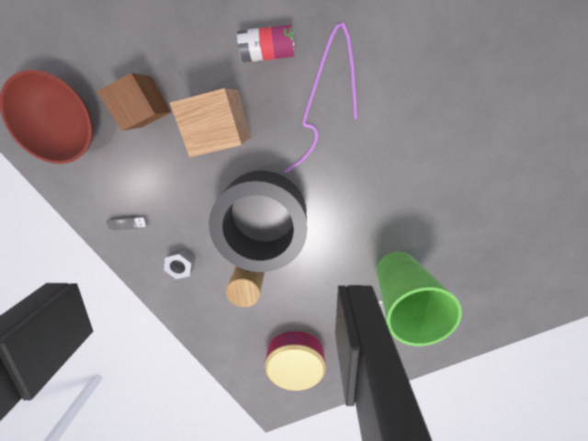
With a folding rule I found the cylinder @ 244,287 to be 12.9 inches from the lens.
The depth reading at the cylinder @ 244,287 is 12.9 inches.
